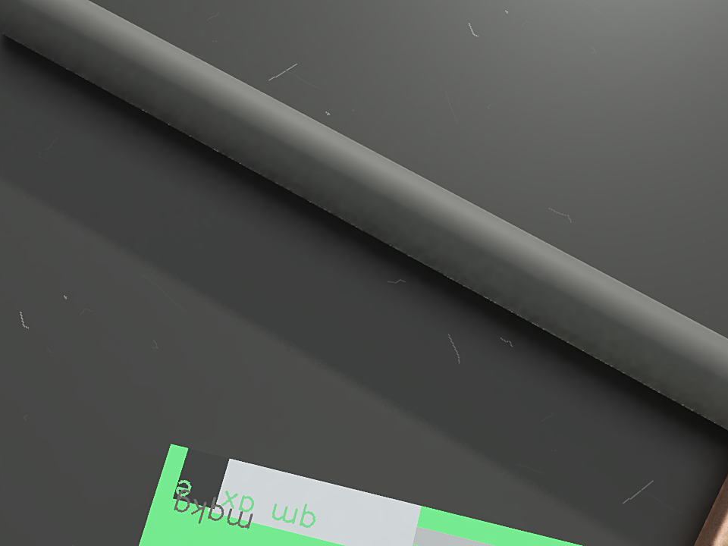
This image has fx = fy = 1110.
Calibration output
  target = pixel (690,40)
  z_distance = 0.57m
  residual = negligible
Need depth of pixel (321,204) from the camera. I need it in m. approx. 0.511m
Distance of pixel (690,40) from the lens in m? 0.57m
